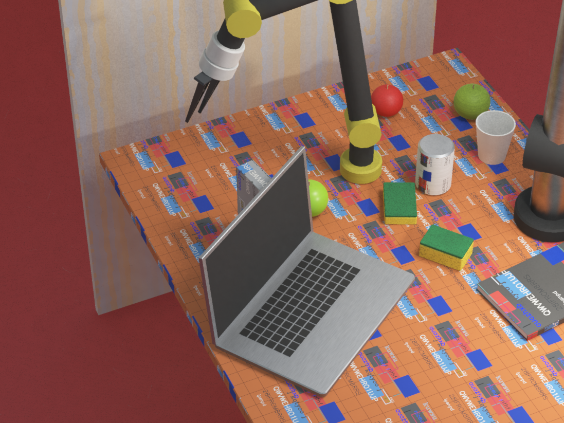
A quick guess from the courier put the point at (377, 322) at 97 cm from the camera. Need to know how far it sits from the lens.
~301 cm
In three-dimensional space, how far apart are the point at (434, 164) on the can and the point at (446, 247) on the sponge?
~19 cm
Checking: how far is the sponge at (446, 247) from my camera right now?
~312 cm
